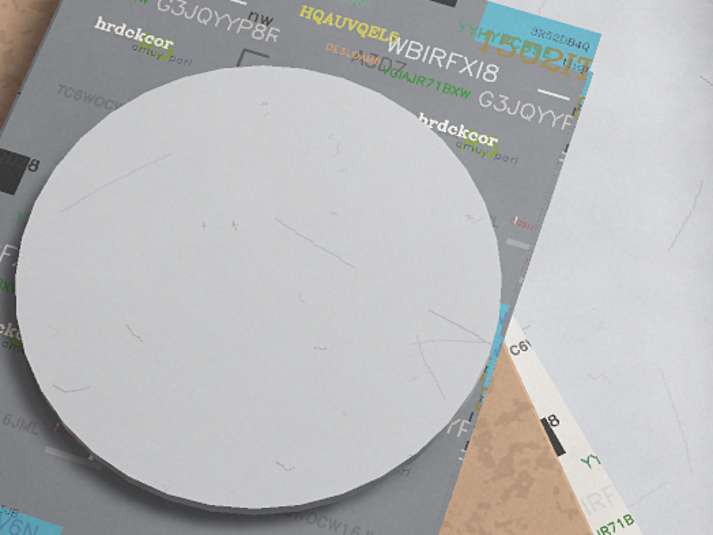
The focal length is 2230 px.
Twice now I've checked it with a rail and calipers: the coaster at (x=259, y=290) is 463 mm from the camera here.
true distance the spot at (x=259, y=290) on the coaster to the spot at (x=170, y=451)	39 mm
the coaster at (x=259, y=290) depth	463 mm
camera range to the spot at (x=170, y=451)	448 mm
